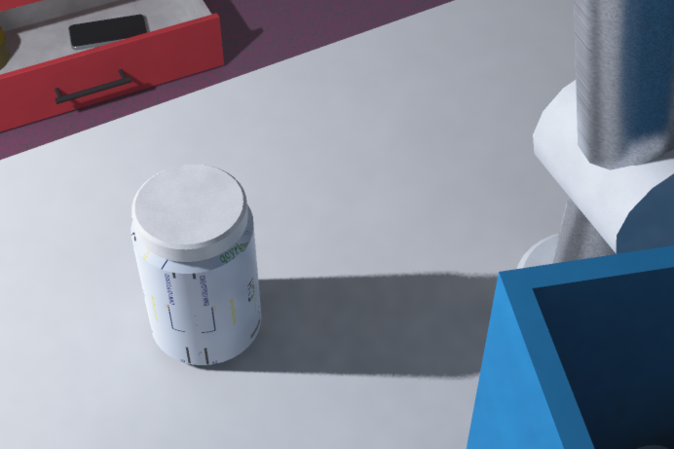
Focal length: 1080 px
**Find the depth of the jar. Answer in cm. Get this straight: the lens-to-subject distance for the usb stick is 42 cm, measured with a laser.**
approximately 61.3 centimetres

